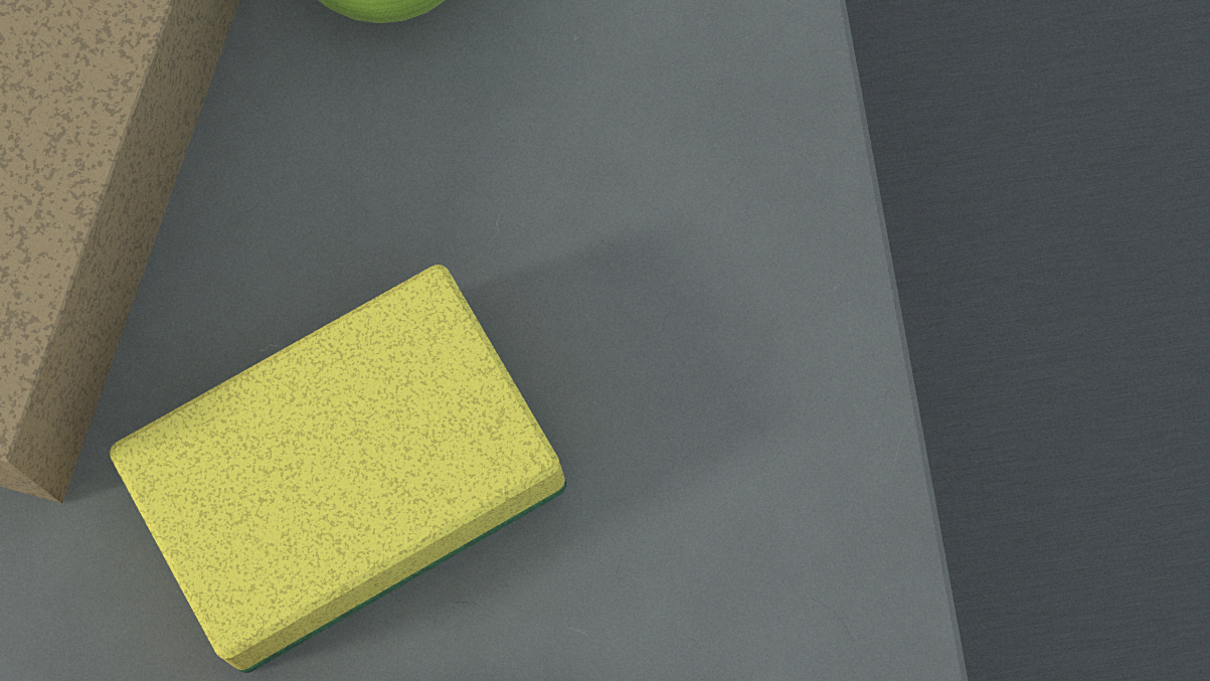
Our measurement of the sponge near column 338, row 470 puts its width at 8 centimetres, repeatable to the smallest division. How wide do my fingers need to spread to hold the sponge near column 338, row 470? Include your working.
True size = 8.0 cm, as given
Answer: 8.0 cm
